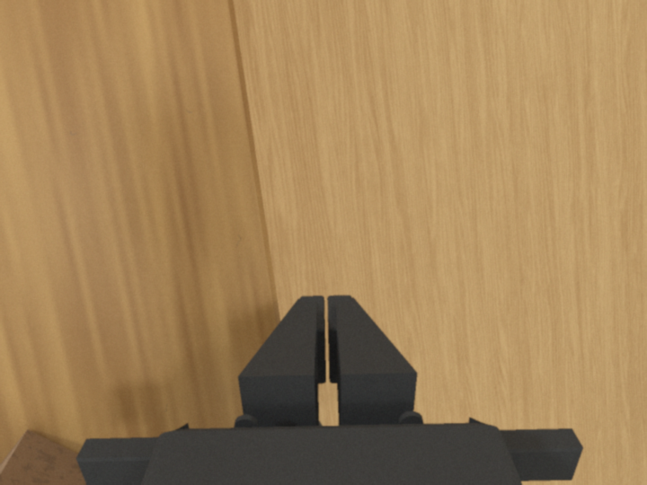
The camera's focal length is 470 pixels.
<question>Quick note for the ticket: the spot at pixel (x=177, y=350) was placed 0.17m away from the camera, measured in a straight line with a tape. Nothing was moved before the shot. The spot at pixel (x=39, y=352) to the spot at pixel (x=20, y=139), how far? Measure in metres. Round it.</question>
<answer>0.07</answer>
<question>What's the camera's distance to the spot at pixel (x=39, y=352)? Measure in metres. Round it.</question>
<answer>0.16</answer>
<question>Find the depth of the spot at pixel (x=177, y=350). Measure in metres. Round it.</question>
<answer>0.17</answer>
